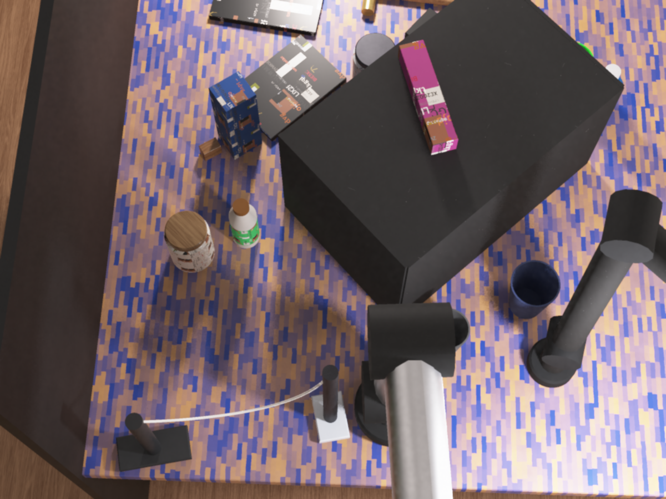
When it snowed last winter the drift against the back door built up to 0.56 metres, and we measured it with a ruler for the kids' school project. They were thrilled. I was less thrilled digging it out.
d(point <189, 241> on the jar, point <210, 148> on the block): 0.25 metres
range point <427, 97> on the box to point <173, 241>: 0.52 metres
